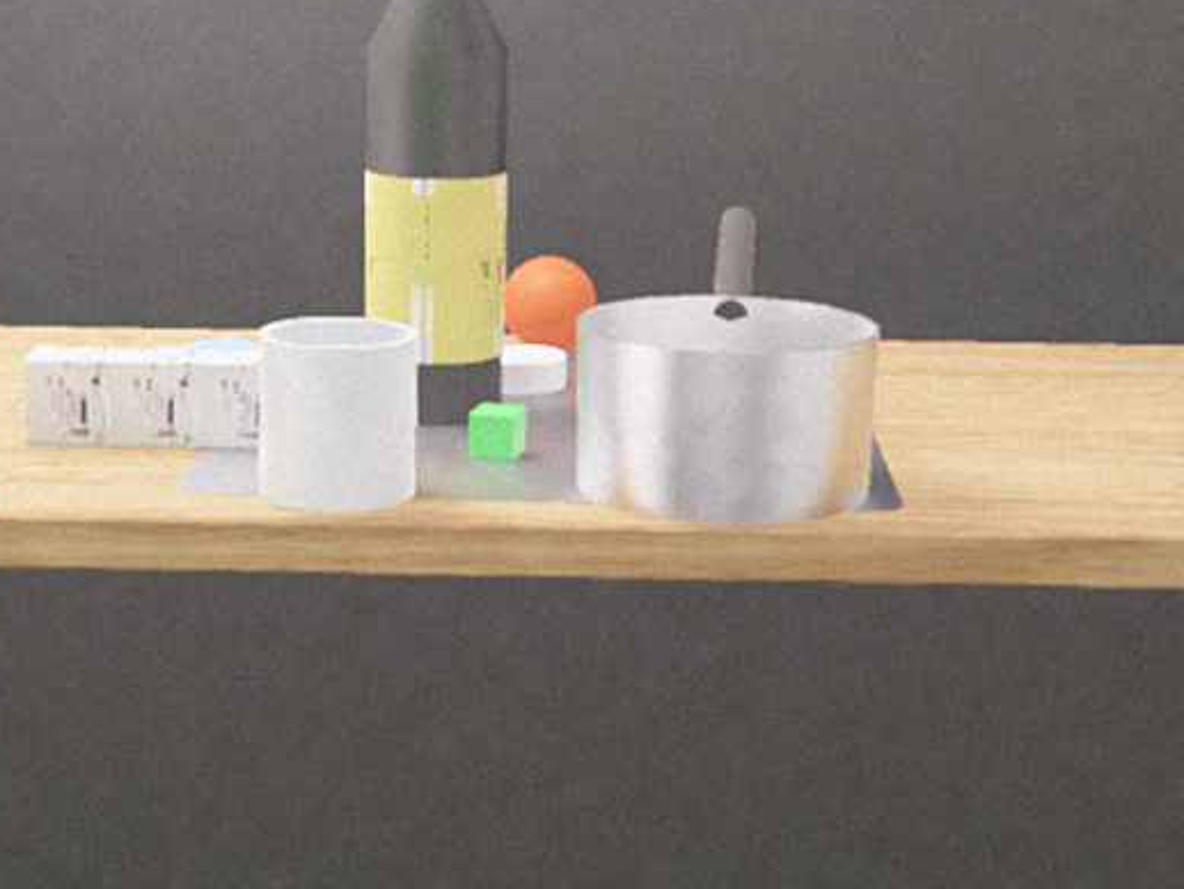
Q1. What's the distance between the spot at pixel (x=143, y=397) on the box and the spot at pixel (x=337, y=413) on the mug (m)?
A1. 0.19 m

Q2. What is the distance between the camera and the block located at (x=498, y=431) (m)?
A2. 1.5 m

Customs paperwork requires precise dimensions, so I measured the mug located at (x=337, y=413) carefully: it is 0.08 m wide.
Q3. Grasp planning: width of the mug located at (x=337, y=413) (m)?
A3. 0.08 m

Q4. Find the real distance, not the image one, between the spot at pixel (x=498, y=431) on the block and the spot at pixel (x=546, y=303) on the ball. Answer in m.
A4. 0.28 m

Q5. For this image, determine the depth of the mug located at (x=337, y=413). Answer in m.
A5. 1.33 m

